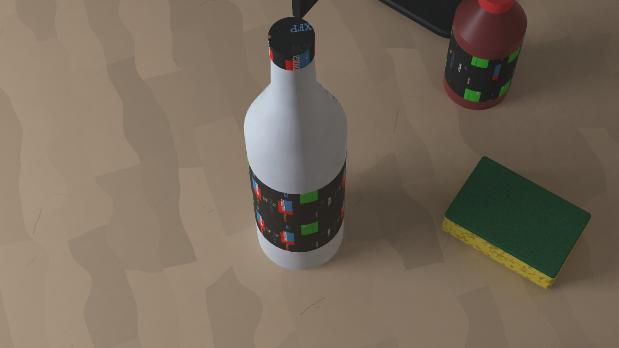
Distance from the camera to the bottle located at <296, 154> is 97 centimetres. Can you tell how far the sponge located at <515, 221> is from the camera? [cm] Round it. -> 117
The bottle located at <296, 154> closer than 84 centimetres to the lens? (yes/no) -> no
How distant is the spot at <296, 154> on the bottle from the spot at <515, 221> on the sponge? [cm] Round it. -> 32
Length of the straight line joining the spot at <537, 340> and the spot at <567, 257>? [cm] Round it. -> 10
